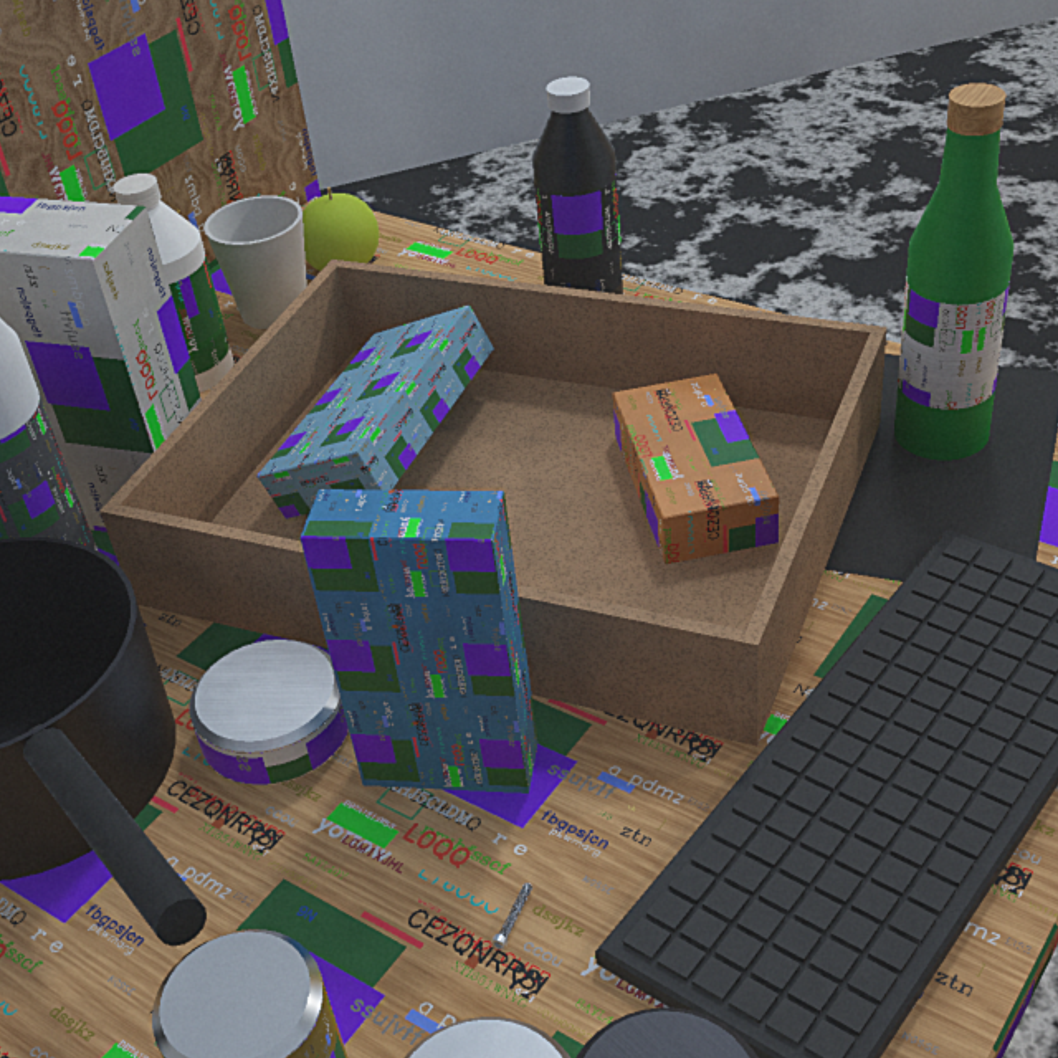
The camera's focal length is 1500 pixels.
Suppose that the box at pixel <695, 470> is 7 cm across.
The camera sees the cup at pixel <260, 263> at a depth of 102 cm.
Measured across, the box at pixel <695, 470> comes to 7 cm.
